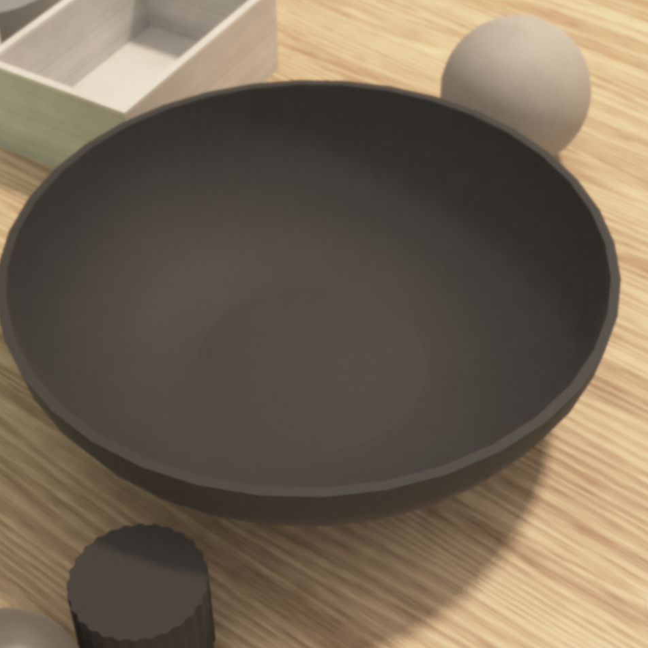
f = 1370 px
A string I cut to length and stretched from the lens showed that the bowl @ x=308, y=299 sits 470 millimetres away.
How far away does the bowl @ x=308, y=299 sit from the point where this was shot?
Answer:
470 millimetres
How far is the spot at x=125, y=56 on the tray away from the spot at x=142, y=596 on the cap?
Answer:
295 millimetres
